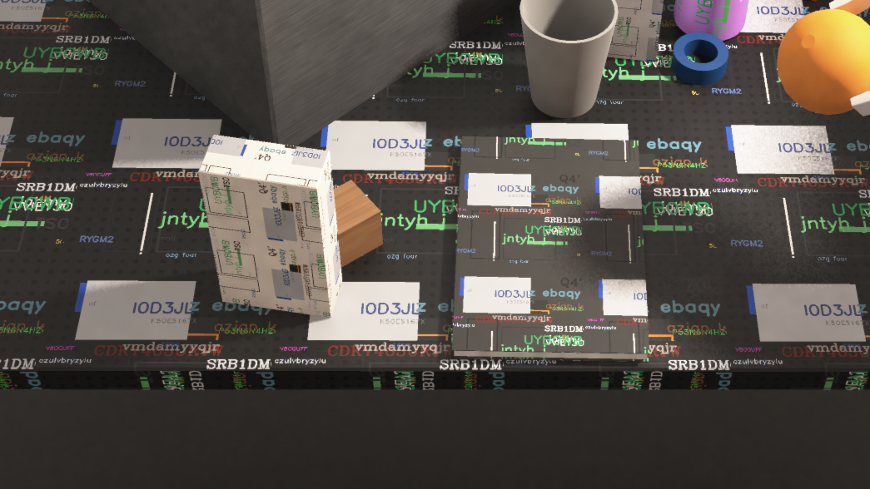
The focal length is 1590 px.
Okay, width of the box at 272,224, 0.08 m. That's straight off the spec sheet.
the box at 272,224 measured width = 0.08 m
